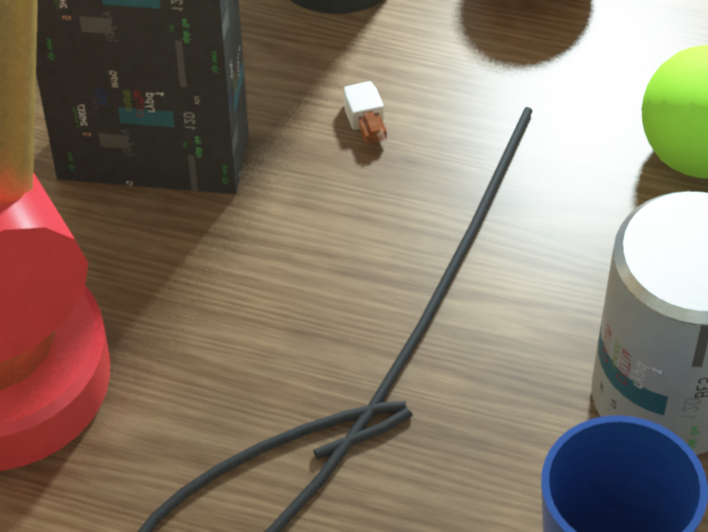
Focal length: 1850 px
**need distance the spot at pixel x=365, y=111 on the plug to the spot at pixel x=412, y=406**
about 18.3 cm

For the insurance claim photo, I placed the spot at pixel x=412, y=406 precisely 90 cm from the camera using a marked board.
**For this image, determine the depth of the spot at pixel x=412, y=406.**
90 cm

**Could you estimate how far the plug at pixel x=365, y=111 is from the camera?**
about 100.6 cm

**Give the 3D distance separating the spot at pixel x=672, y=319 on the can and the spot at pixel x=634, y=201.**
about 19.3 cm

